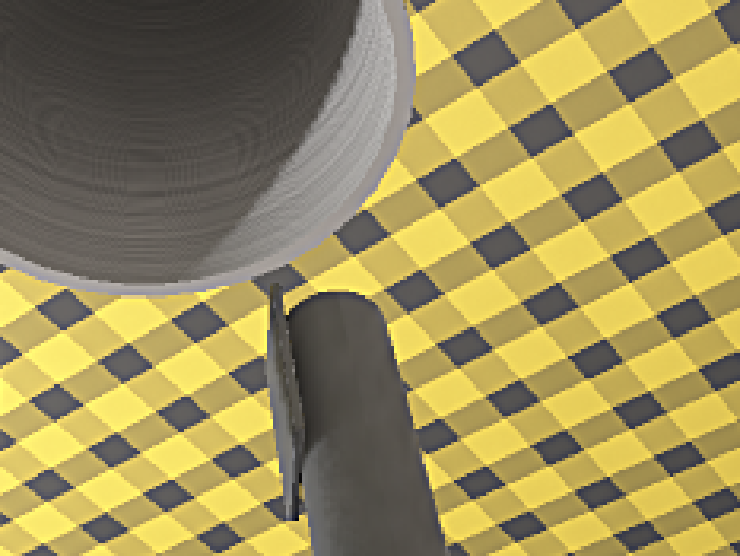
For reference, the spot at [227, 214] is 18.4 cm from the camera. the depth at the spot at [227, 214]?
18.4 cm

